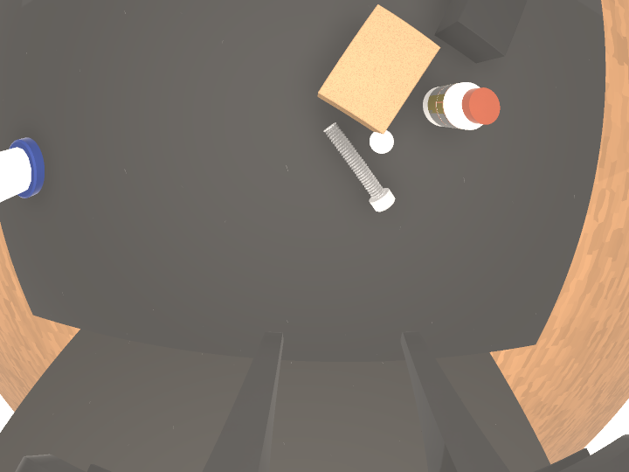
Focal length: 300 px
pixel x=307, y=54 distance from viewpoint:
0.261 meters
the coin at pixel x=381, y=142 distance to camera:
0.293 meters
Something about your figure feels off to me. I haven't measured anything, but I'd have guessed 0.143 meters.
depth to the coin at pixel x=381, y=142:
0.293 meters
